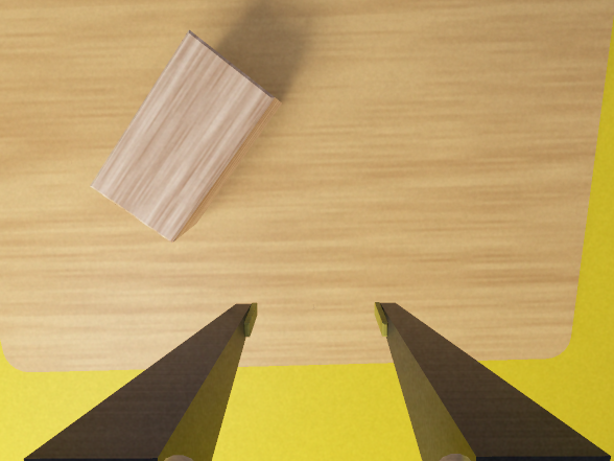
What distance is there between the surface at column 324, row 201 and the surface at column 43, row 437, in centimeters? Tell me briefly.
Estimated: 25.8 cm.
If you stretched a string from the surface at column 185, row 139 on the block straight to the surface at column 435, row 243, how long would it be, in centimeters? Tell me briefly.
roughly 15.8 cm
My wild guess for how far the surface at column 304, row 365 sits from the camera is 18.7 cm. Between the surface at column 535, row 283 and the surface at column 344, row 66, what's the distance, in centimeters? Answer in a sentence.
I'd say 17.9 cm.
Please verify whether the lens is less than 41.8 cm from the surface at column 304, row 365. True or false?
True.
